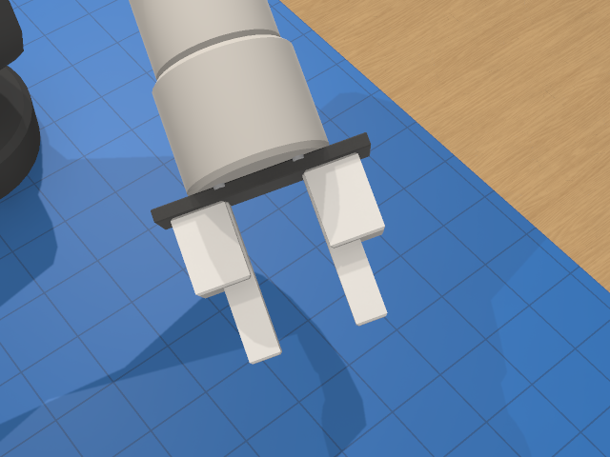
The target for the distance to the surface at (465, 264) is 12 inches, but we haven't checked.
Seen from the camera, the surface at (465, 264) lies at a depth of 22 inches.
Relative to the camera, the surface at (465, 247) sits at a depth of 23 inches.
